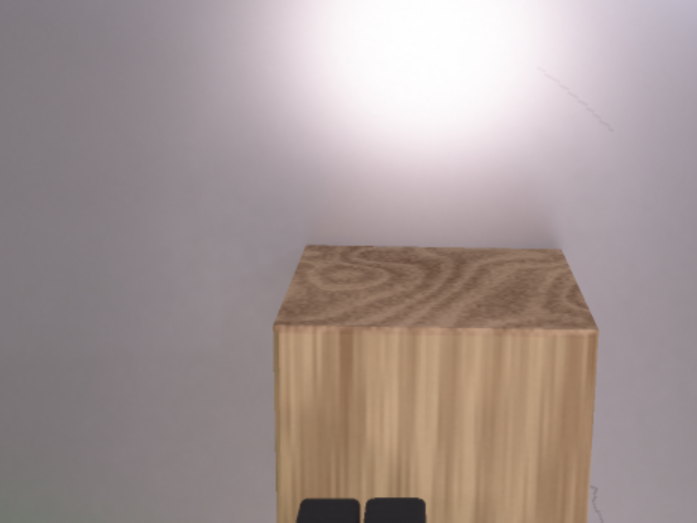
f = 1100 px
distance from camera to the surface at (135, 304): 21.7 centimetres
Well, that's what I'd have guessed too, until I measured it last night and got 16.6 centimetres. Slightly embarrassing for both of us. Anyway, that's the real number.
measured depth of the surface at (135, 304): 16.6 centimetres
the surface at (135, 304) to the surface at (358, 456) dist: 5.2 centimetres
